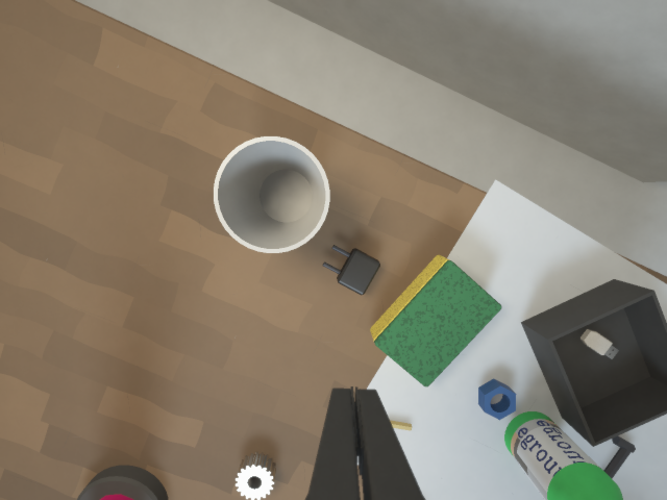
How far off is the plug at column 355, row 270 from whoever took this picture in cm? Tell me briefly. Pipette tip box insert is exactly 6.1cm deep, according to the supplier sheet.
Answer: Roughly 38.5 cm from the viewpoint.
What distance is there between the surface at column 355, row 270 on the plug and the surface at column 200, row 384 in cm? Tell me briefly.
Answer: About 20.1 cm apart.
